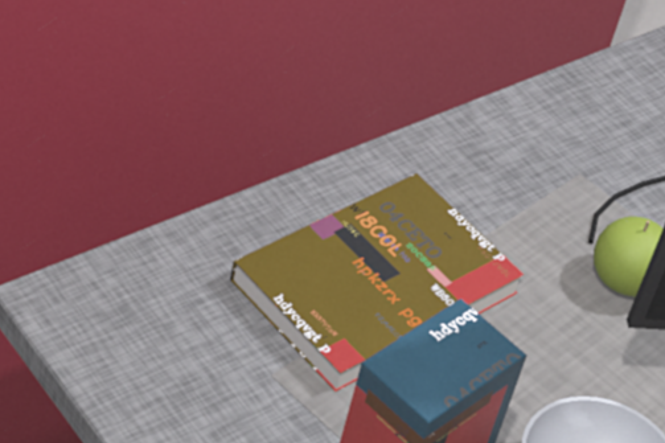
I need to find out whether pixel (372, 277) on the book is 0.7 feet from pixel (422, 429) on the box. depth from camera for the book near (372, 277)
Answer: about 5.1 feet
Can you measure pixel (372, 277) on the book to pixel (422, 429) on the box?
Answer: about 0.9 feet
